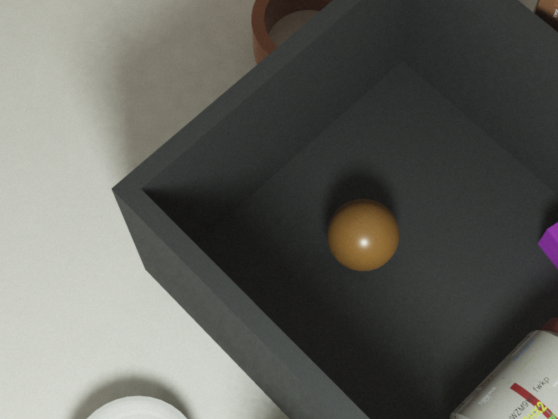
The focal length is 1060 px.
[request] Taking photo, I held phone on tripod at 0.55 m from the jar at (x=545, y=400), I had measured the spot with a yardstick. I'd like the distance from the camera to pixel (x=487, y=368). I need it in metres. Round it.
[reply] 0.63 m
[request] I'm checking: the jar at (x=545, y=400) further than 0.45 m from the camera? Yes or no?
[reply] Yes
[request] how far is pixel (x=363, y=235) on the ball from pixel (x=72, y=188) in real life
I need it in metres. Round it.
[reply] 0.19 m
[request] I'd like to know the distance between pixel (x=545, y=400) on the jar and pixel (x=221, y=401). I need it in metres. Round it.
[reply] 0.19 m
